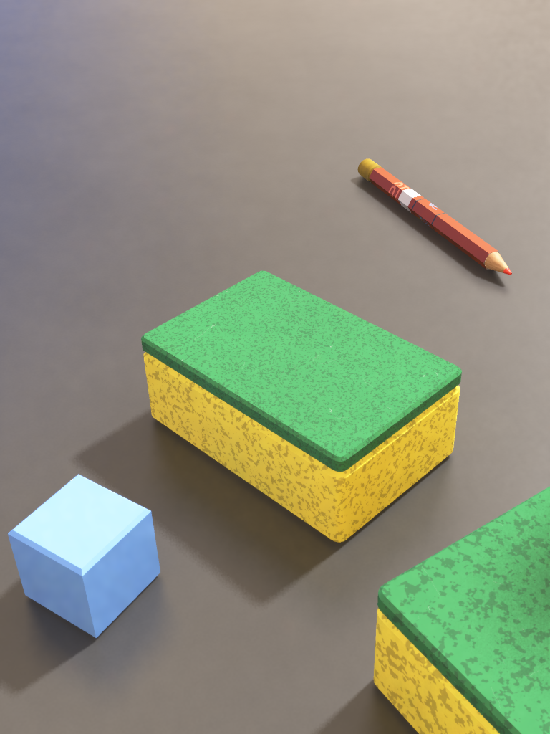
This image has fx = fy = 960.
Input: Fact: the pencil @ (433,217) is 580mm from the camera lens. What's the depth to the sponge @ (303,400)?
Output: 383mm.
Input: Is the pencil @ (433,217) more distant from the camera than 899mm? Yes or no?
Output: No.
